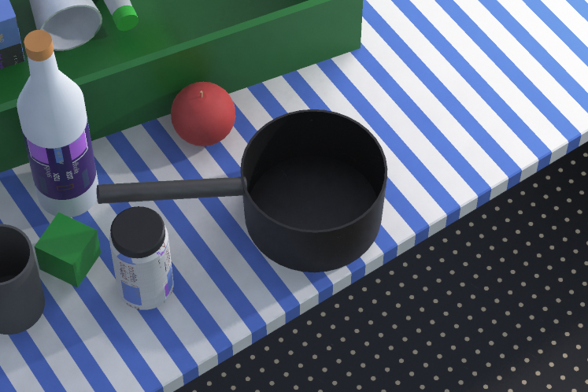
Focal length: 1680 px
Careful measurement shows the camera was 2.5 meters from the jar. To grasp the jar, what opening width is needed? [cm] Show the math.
Depth ≈ 250.0 cm (given)
Edge pixels: (113, 262), (169, 253)
Size in the image = √((169 - 113)² + (262 - 253)²) = 57 px
Physical size = depth × size in the image / focal length = 250.0 × 57 / 1680 = 8.5 cm
